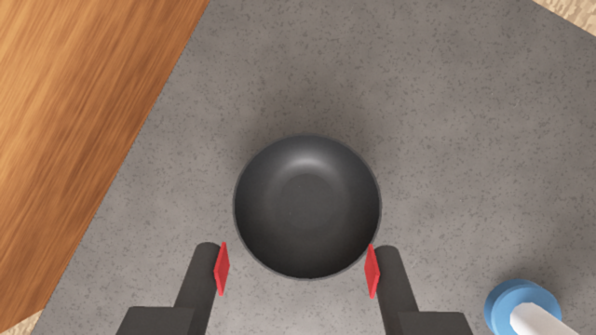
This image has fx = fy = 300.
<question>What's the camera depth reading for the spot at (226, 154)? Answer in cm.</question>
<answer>42</answer>
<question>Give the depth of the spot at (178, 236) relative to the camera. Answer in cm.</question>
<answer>43.1</answer>
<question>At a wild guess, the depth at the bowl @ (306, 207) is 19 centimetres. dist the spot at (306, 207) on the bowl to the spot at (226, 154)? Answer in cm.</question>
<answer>13.5</answer>
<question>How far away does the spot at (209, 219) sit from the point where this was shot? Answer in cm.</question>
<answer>42.7</answer>
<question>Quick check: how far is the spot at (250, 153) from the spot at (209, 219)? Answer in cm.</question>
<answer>11.2</answer>
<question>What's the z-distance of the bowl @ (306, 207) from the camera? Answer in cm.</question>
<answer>41.4</answer>
